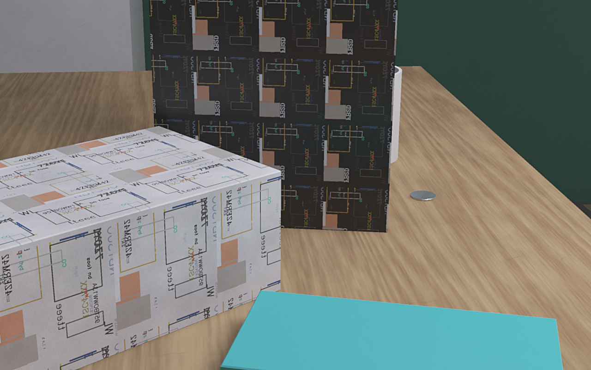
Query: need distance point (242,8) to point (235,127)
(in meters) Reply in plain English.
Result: The distance is about 0.098 meters.
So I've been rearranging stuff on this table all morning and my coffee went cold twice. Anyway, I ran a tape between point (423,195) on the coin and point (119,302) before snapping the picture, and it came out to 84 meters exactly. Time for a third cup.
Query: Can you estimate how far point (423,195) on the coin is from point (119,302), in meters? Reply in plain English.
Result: That 84 meters doesn't fit this picture. I'd estimate 0.371 meters.
